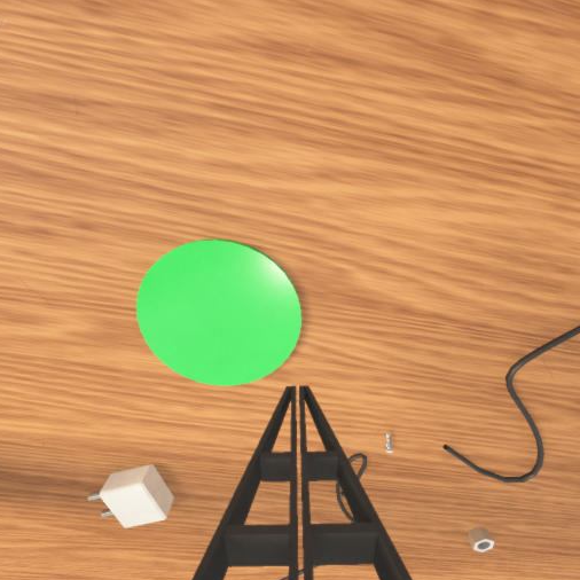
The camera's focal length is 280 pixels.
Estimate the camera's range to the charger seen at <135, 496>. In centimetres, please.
19.3 cm.

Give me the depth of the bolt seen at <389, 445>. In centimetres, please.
19.6 cm.

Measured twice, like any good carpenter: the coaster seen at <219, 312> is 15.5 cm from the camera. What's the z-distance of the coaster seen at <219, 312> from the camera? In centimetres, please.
15.5 cm.

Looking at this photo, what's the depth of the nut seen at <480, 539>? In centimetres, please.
23.3 cm.

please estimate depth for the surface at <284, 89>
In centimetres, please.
11.9 cm.

